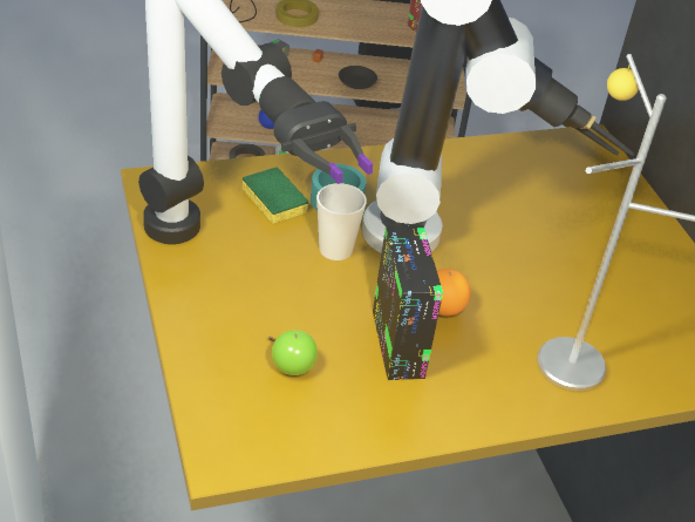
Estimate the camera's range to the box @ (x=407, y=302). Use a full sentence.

The distance between the lens and the box @ (x=407, y=302) is 5 feet.

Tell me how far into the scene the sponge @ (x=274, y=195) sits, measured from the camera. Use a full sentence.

The camera sees the sponge @ (x=274, y=195) at a depth of 6.2 feet.

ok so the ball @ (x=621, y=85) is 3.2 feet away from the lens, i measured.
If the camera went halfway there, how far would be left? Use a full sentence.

That would be 1.6 feet.

